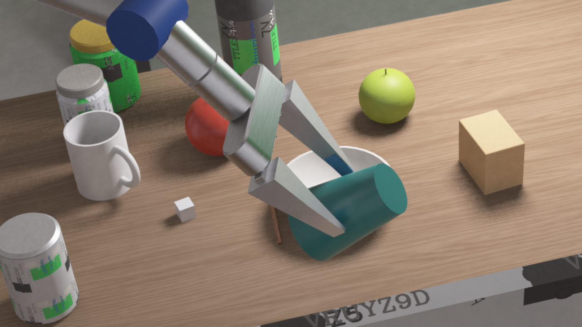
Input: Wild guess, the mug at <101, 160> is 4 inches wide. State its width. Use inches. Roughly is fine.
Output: About 3 inches.
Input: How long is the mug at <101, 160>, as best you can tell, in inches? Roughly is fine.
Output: About 4 inches.
